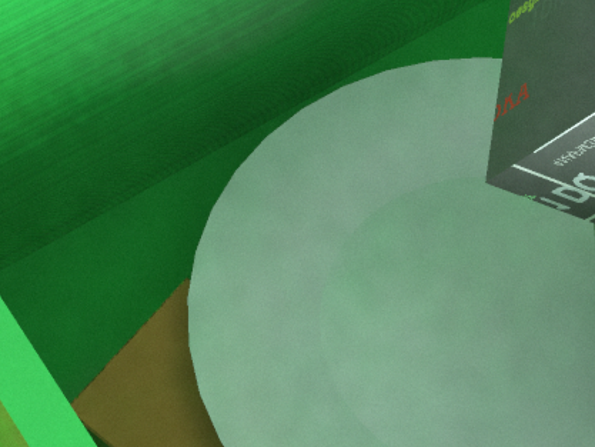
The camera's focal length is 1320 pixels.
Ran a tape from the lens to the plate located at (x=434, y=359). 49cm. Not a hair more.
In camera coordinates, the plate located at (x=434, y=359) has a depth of 49cm.
